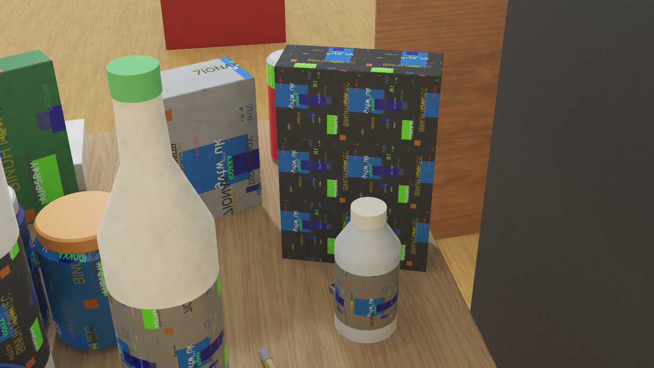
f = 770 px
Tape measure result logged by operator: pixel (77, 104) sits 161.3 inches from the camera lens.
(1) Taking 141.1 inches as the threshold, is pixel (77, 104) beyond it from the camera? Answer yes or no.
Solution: yes
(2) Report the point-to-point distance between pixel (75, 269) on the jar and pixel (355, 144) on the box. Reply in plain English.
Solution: As the crow flies, pixel (75, 269) on the jar to pixel (355, 144) on the box is 13.3 inches.
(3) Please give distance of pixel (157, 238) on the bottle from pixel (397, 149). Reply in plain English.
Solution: Between pixel (157, 238) on the bottle and pixel (397, 149), the distance is 14.6 inches.
